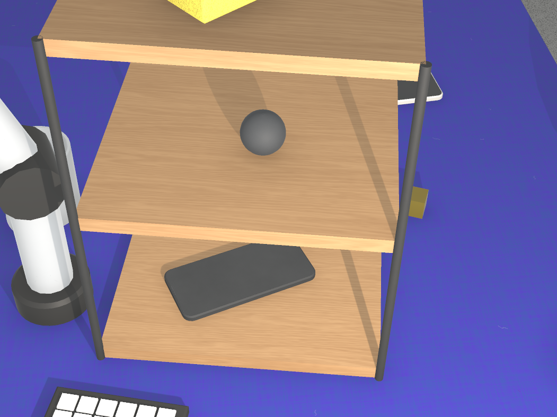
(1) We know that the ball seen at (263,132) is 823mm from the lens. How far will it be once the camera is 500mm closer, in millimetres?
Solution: 323mm
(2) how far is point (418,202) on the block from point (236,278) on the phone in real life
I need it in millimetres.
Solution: 244mm
